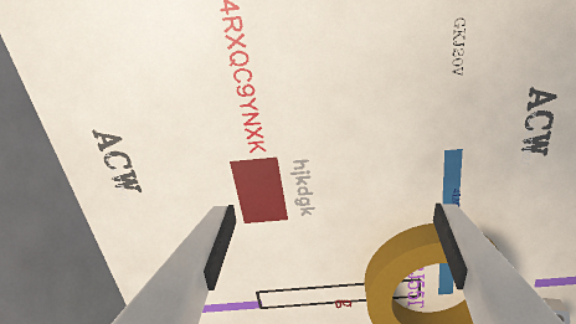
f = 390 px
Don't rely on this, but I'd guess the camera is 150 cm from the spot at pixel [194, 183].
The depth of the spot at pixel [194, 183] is 29.1 cm.
